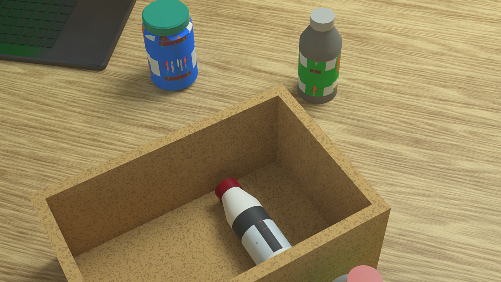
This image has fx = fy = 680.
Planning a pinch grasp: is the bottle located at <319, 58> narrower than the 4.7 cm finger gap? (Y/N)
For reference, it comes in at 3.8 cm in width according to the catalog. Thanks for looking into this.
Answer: Y
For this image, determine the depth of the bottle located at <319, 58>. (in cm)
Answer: ~61.7 cm
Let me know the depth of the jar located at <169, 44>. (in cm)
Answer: ~62.8 cm
